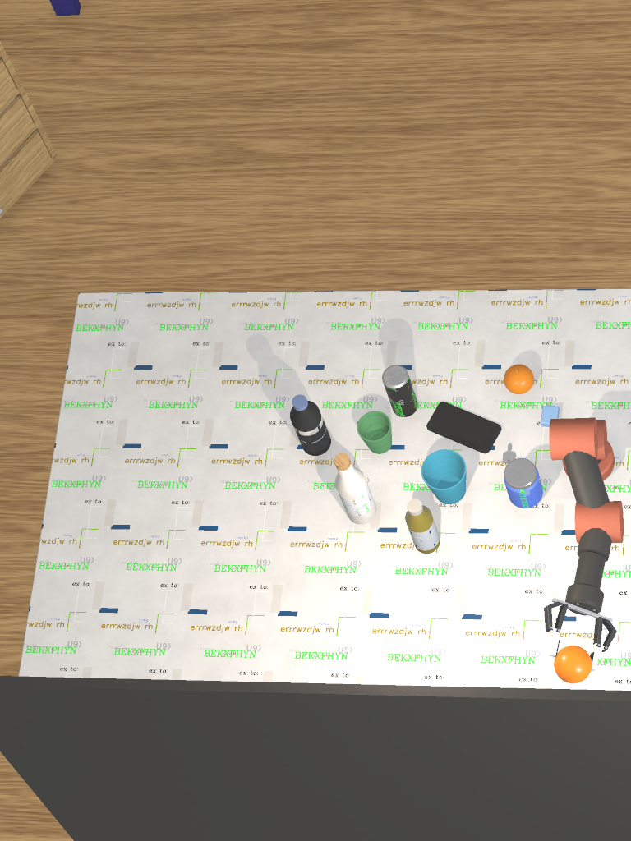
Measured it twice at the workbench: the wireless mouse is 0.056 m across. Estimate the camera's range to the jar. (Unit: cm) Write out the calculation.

Physical size ≈ 6.8 cm
Opposite edges: (506, 487), (540, 479)
Size in pixels = √((540 − 506)² + (487 − 479)²) = 35 px
Focal length ≈ 2710 px
Depth = focal length × physical size / size in pixels = 2710 × 6.8 / 35 = 526.5 cm
